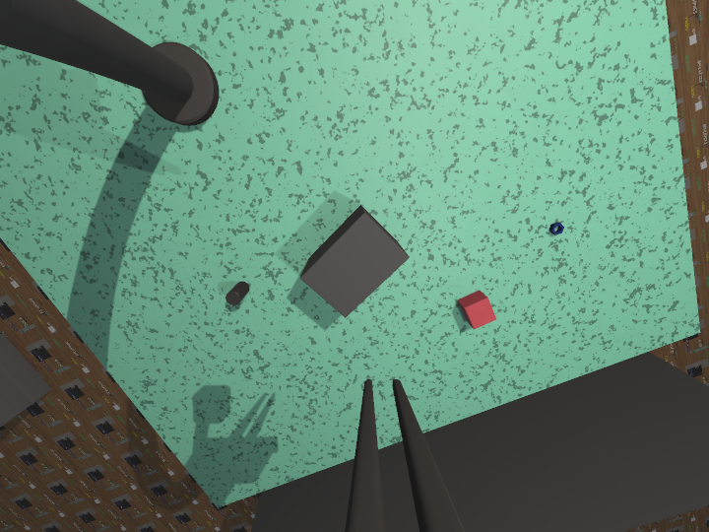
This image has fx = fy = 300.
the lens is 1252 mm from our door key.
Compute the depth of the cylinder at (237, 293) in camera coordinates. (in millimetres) roughly 429 mm
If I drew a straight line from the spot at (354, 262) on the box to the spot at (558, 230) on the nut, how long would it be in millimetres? roughly 326 mm
